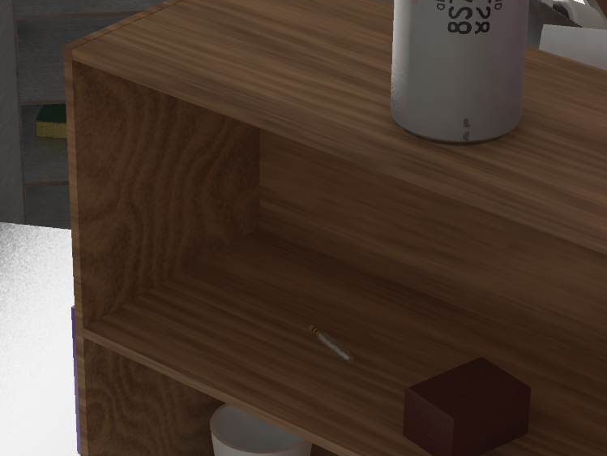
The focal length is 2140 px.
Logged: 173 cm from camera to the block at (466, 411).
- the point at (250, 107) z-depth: 170 cm.
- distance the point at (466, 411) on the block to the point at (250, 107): 30 cm.
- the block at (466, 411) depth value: 173 cm.
